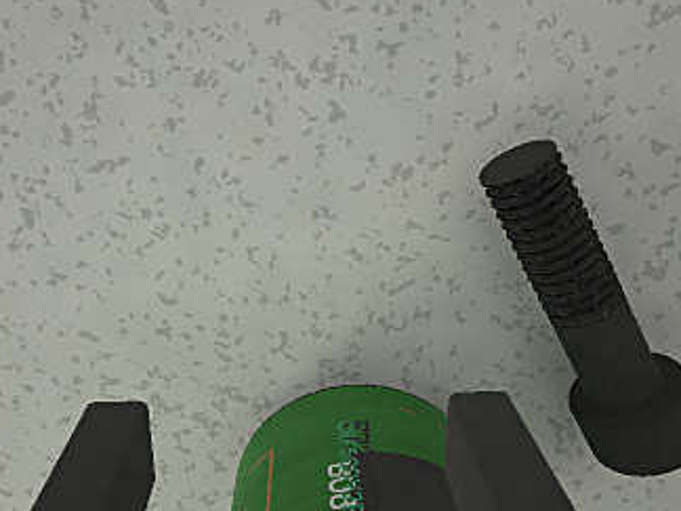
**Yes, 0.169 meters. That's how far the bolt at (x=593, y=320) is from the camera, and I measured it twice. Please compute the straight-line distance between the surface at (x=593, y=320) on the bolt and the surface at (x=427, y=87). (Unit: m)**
roughly 0.076 meters

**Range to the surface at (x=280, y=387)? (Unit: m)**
roughly 0.203 meters

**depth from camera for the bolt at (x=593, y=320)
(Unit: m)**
0.169 meters

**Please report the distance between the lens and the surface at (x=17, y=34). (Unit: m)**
roughly 0.161 meters

